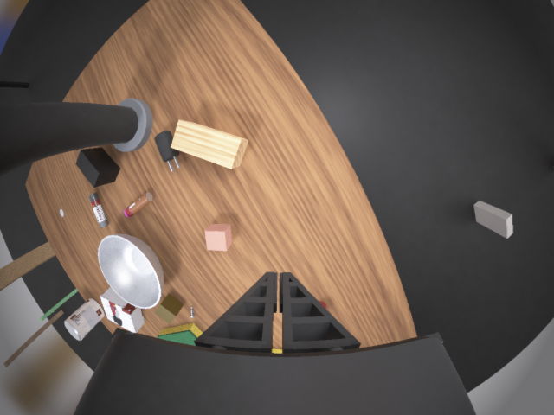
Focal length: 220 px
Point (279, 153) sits 297 mm from the camera.
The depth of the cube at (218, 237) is 305 mm.
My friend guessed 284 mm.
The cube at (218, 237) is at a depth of 305 mm.
